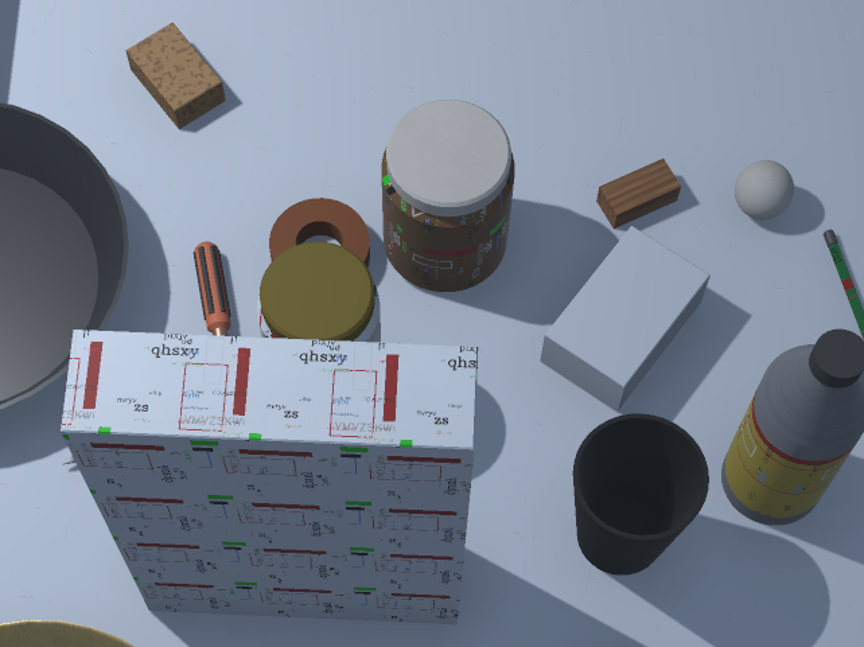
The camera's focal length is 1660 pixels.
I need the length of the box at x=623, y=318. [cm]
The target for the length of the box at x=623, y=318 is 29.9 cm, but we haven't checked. Maybe 10.8 cm.
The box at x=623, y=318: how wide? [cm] Approximately 6.8 cm.
